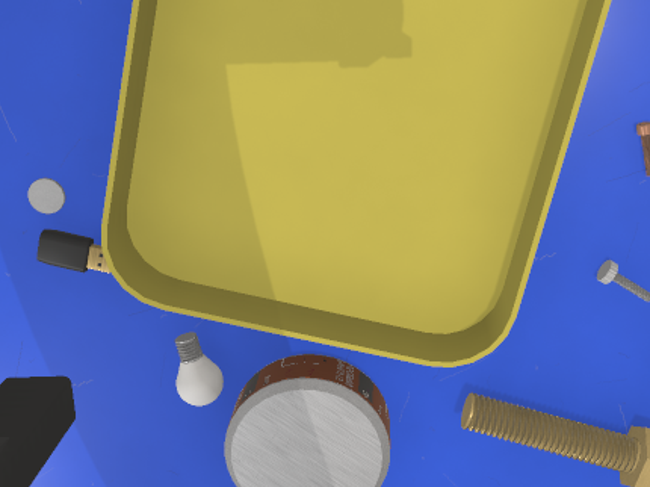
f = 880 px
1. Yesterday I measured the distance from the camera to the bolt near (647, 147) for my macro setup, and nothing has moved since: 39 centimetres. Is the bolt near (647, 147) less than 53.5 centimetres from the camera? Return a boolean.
True
